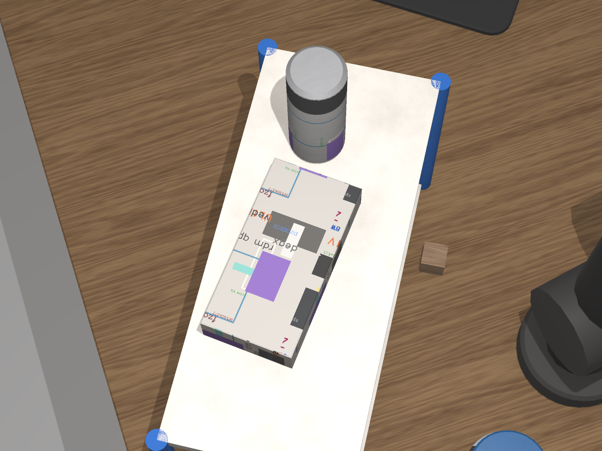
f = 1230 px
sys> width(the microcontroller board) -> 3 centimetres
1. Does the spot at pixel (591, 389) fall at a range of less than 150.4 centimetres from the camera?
Yes.
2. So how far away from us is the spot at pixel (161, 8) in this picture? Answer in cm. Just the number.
150.4
